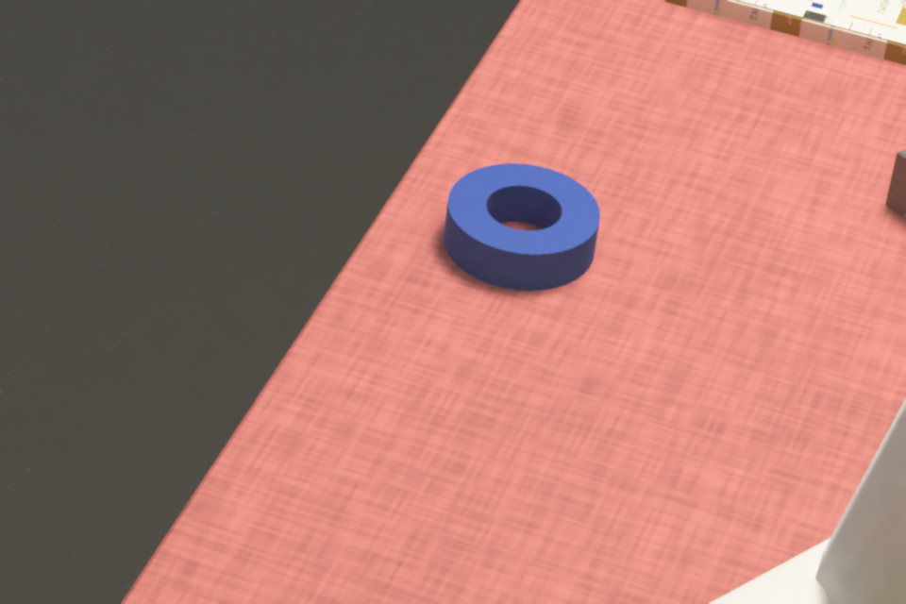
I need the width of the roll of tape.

0.06 meters

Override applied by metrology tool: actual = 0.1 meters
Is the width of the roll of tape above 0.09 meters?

Yep

